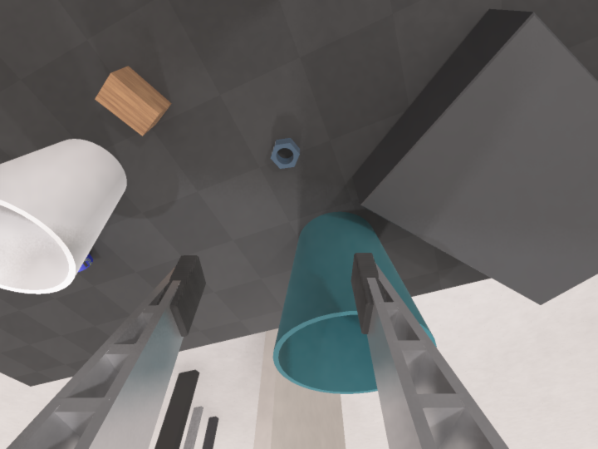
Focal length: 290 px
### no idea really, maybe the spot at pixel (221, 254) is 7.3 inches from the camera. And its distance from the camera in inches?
9.7

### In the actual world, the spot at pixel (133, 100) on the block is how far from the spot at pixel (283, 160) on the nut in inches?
3.5

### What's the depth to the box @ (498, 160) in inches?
6

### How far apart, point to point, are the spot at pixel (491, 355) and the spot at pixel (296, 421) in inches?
60.4

